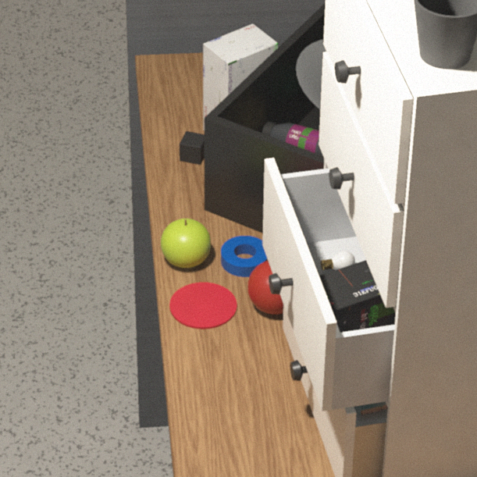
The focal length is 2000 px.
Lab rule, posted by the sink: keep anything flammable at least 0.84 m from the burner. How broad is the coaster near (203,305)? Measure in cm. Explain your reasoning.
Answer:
Depth ≈ 280.2 cm
Edge pixels: (169, 305), (236, 305)
Size in pixels = 236 − 169 = 67 px
True size = depth × size in pixels ÷ focal length = 280.2 × 67 ÷ 2000 = 9.4 cm
